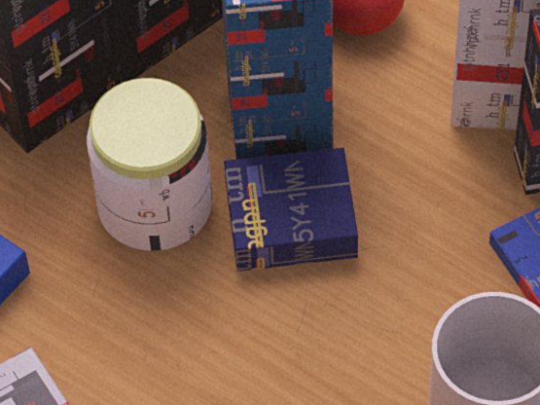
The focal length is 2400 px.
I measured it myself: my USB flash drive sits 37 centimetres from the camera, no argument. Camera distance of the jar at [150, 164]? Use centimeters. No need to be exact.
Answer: approximately 164 centimetres
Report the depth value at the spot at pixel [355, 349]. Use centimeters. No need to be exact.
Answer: approximately 168 centimetres
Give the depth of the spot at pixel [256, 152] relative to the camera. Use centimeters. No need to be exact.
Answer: approximately 176 centimetres
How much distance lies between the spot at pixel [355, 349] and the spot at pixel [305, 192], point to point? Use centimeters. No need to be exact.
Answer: approximately 12 centimetres
